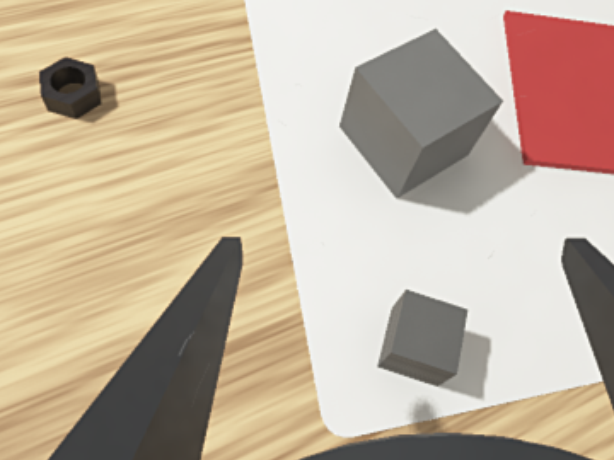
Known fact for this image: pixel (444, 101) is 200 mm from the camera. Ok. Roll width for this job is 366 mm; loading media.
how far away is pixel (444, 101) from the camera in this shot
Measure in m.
0.2 m
